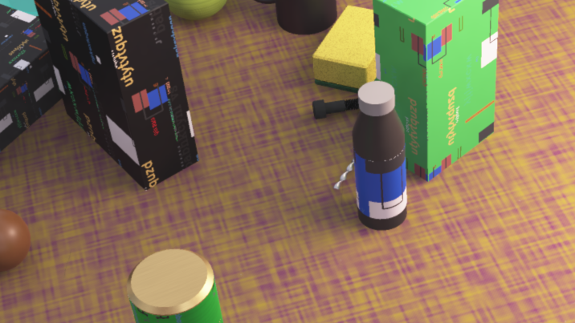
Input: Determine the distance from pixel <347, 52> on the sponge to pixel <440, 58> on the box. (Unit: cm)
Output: approximately 19.2 cm
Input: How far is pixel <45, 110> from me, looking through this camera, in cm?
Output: approximately 124.1 cm
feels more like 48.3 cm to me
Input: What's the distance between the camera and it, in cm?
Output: approximately 124.1 cm
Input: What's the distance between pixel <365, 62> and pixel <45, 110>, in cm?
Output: approximately 33.6 cm
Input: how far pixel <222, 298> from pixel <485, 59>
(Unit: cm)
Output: approximately 31.8 cm
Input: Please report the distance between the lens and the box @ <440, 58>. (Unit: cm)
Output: approximately 103.2 cm
